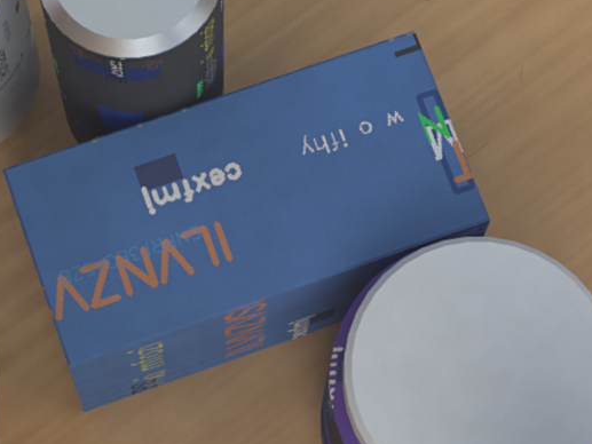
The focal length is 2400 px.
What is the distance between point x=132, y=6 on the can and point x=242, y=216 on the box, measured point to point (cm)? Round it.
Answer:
8 centimeters
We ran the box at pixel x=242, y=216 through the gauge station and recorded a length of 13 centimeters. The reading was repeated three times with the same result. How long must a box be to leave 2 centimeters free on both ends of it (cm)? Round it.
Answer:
17 centimeters
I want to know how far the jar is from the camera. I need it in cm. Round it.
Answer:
67 centimeters
